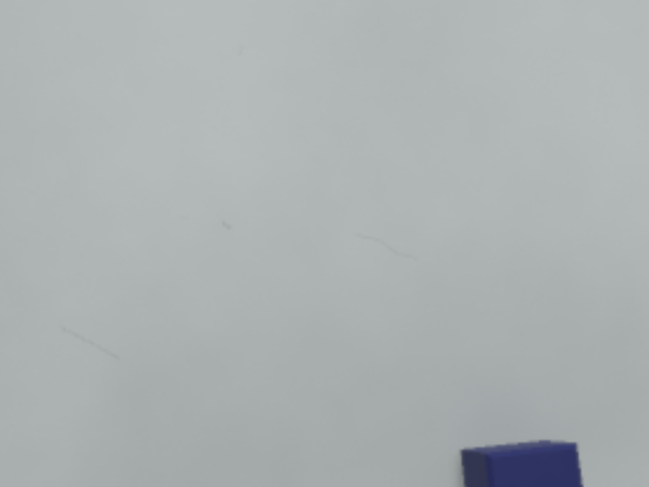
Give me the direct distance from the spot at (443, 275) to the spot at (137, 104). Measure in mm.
81

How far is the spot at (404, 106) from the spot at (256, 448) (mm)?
87

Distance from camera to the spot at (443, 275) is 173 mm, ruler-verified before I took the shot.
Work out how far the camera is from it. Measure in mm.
173

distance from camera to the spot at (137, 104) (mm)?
175

